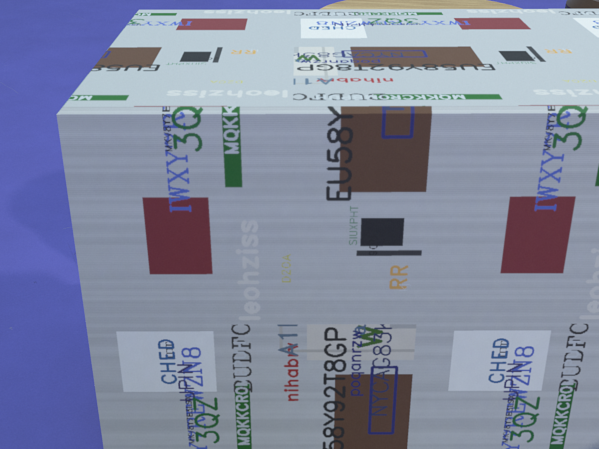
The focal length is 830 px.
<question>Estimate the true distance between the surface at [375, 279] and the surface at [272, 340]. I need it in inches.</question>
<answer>0.8</answer>
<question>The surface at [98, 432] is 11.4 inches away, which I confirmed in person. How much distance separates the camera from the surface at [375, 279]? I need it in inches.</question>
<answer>4.9</answer>
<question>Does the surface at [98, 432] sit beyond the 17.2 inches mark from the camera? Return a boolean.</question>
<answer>false</answer>
